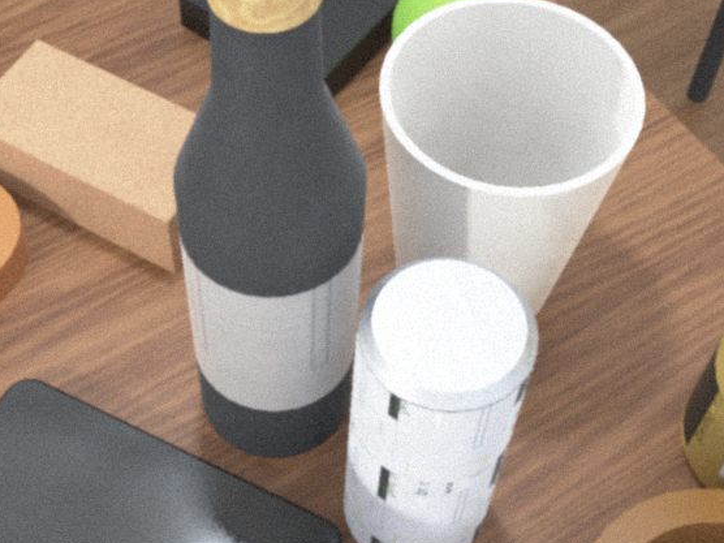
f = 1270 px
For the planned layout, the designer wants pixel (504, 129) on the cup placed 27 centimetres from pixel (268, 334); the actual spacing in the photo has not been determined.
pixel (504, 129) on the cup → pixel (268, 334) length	16 centimetres
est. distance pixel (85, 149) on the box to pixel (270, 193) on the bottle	19 centimetres
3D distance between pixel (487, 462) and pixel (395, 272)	7 centimetres
